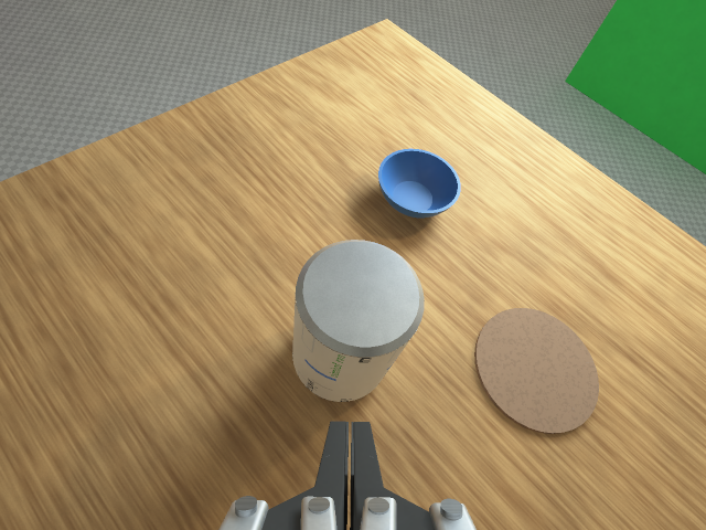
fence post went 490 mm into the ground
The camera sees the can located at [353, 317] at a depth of 228 mm.
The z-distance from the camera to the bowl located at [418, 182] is 429 mm.
